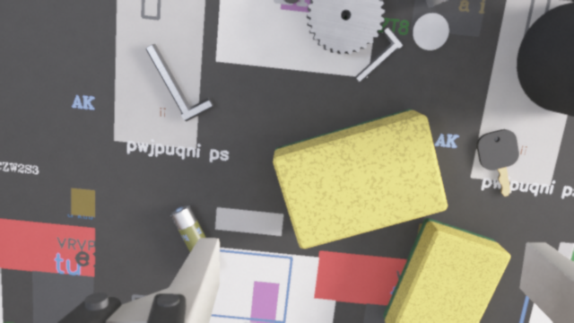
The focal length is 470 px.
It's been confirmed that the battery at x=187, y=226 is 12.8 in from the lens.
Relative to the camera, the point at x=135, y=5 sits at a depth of 12 in.
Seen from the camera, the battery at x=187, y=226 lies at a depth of 12.8 in.
